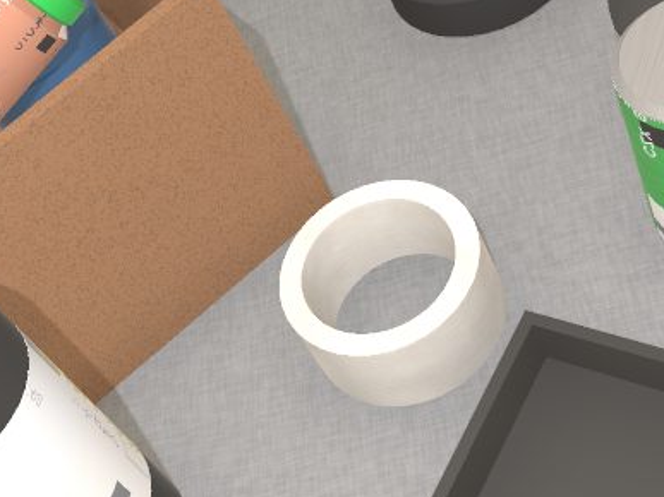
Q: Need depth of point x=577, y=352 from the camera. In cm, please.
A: 58.8 centimetres.
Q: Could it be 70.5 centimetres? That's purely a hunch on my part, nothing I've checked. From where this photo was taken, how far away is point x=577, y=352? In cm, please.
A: 58.8 centimetres.
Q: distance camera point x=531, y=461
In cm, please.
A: 58.2 centimetres.
